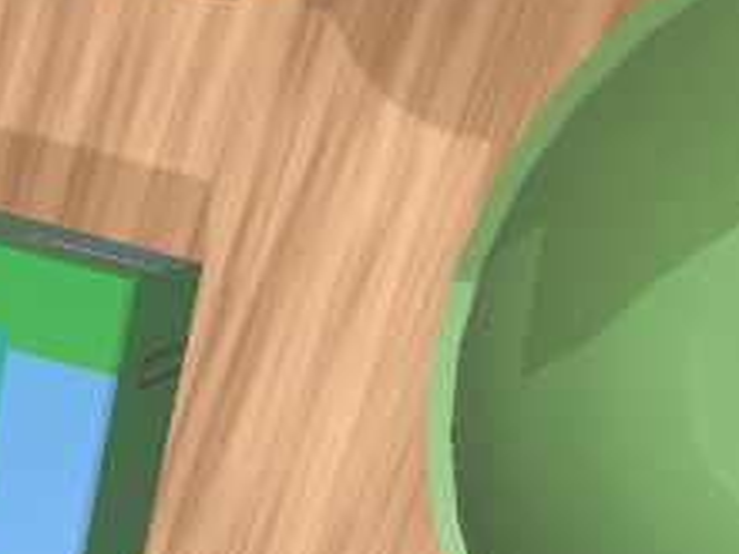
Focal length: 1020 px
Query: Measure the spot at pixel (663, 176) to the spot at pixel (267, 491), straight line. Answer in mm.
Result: The direct distance between the spot at pixel (663, 176) and the spot at pixel (267, 491) works out to 85 mm.
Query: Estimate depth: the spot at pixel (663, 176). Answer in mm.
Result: The spot at pixel (663, 176) is at a depth of 152 mm.
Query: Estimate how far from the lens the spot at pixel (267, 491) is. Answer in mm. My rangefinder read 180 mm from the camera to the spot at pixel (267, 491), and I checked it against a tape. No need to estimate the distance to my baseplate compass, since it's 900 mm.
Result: Measured from the camera, the spot at pixel (267, 491) is 180 mm away.
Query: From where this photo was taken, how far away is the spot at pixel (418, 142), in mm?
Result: The distance from the camera to the spot at pixel (418, 142) is 173 mm.
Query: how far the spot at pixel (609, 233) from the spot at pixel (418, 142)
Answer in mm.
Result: Measured point to point, the spot at pixel (609, 233) and the spot at pixel (418, 142) are 37 mm apart.
